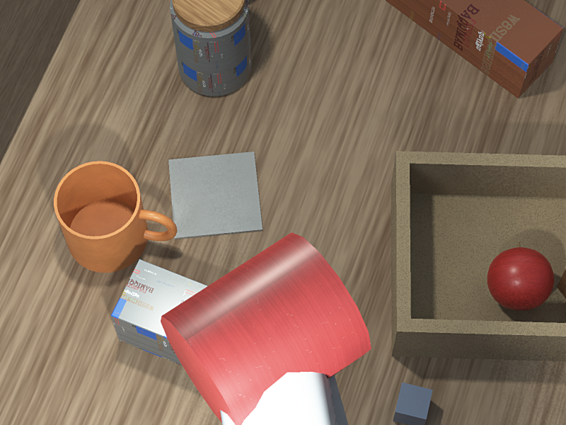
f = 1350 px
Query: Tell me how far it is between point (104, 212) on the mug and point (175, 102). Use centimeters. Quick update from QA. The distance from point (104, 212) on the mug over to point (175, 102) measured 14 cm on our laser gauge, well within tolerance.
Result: 14
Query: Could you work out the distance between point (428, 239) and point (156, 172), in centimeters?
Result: 27.5
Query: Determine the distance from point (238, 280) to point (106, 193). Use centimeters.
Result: 54.6
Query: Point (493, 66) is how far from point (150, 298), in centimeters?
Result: 42.6
